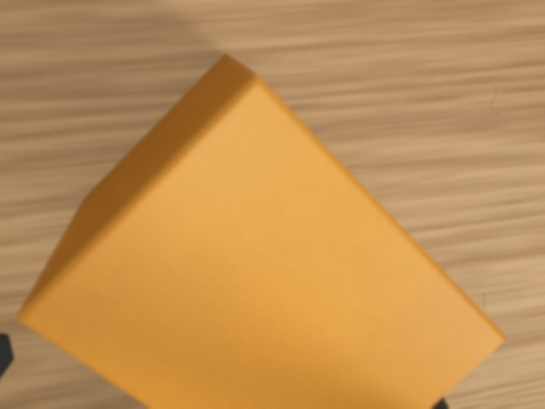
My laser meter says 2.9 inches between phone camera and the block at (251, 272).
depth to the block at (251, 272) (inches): 2.9
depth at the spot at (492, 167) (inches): 5.3
